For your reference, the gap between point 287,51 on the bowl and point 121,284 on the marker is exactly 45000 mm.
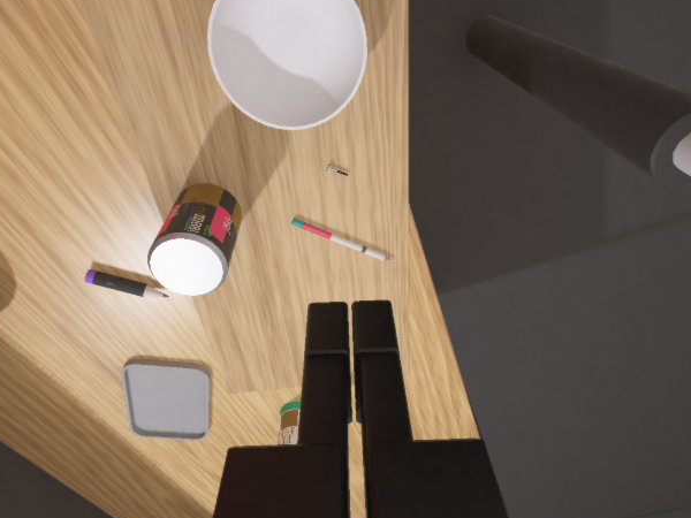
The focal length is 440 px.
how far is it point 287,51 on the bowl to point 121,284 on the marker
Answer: Roughly 344 mm. The 45000 mm figure must have the wrong number or unit.
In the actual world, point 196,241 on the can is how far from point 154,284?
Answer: 205 mm
